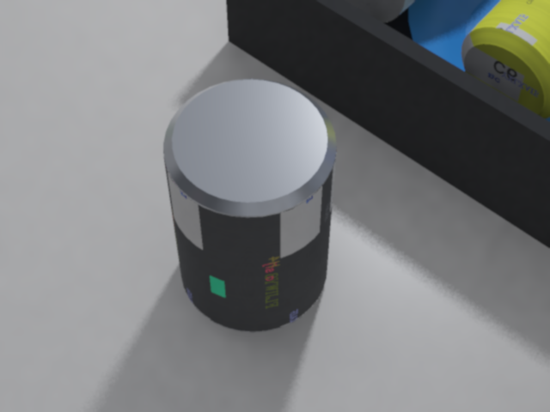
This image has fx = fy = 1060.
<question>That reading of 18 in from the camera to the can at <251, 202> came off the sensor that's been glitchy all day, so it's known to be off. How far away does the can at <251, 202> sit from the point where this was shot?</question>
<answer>16.9 in</answer>
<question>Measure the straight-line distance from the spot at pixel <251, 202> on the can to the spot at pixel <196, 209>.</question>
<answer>1 in</answer>
